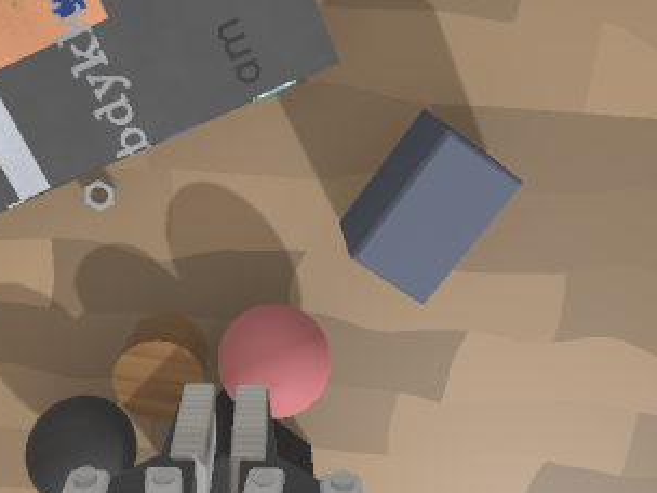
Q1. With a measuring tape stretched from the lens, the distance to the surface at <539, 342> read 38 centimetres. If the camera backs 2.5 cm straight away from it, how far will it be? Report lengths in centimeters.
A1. 40.5 cm

